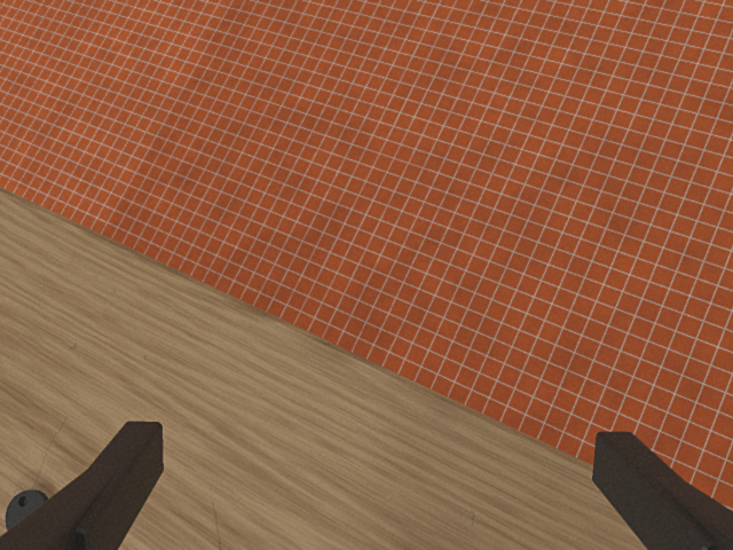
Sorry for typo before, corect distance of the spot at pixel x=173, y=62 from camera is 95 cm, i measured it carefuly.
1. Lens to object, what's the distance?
Seen from the camera, the spot at pixel x=173, y=62 lies at a depth of 95 cm.
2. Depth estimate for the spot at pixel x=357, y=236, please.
The spot at pixel x=357, y=236 sits 79.6 cm from the camera.
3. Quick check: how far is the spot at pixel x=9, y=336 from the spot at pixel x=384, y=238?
Straight-line distance, the spot at pixel x=9, y=336 to the spot at pixel x=384, y=238: 57.3 cm.
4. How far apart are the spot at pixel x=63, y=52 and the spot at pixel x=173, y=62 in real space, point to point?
The vector from the spot at pixel x=63, y=52 to the spot at pixel x=173, y=62 has a length of 20.7 cm.
